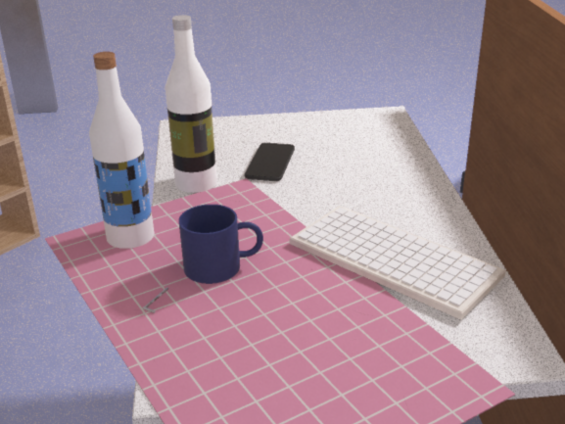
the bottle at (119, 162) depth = 43.3 in
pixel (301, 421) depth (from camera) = 33.7 in
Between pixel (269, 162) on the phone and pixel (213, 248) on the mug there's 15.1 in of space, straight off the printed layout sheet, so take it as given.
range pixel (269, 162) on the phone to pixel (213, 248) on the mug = 15.1 in
